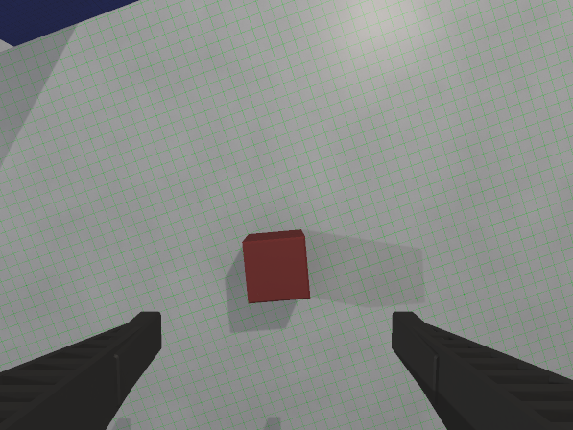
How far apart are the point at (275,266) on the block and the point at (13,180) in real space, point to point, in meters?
approx. 0.223 metres
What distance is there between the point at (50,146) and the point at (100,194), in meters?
approx. 0.054 metres
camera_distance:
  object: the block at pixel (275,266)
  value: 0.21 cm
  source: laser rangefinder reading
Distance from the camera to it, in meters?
It looks closer to 0.206 metres, so I'd double-check that 0.21 cm.
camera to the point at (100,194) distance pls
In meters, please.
approx. 0.243 metres
